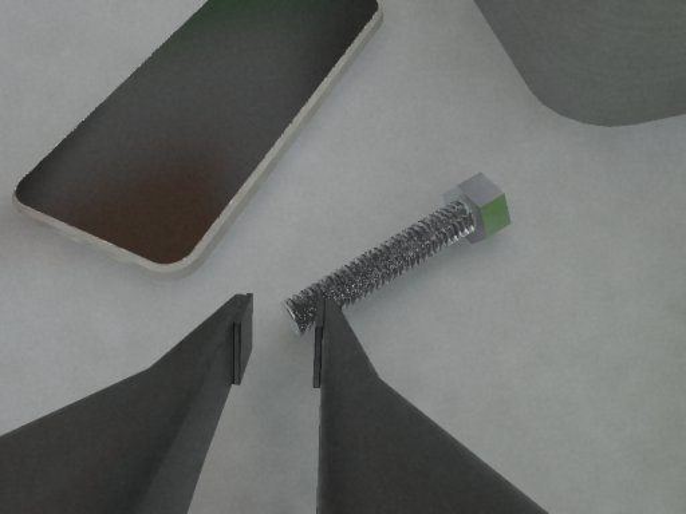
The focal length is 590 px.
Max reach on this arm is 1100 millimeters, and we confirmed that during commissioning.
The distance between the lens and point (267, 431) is 159 millimeters.
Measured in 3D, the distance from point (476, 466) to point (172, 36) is 229 millimeters.
